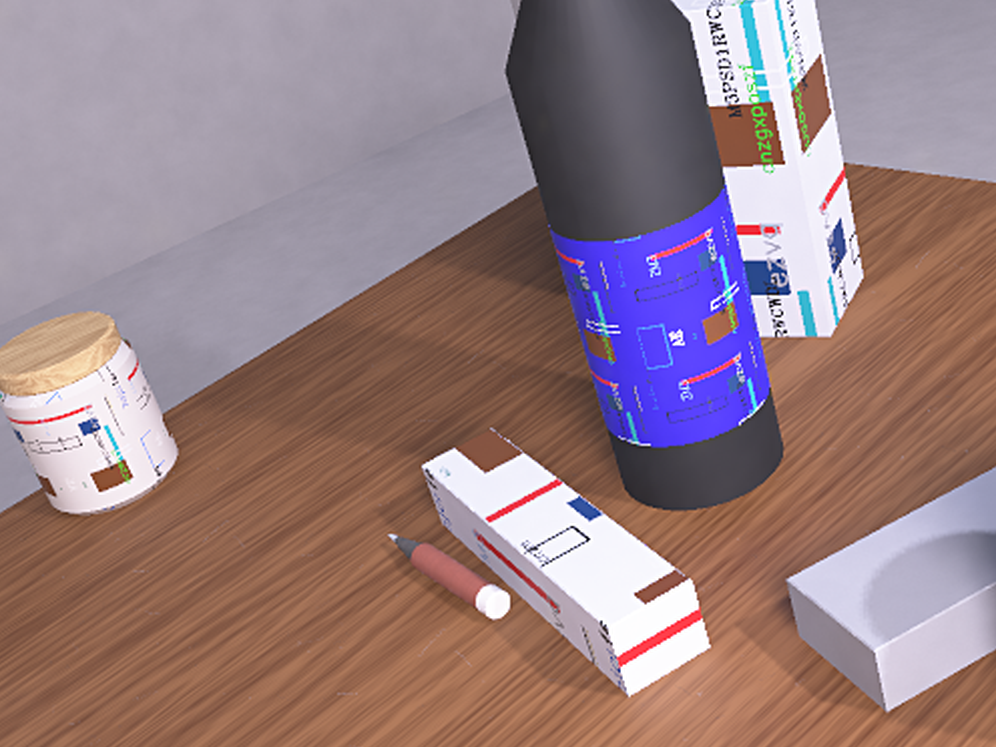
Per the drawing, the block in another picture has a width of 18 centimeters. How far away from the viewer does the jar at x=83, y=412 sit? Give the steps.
True span ≈ 8.1 cm
Endpoints: (21, 445), (147, 382)
Apparent span = sqrt((147 - 21)^2 + (445 - 382)^2) = 141 px
Focal length ≈ 1570 px
Depth = focal length * true span / apparent span = 1570 * 8.1 / 141 = 90.2 cm
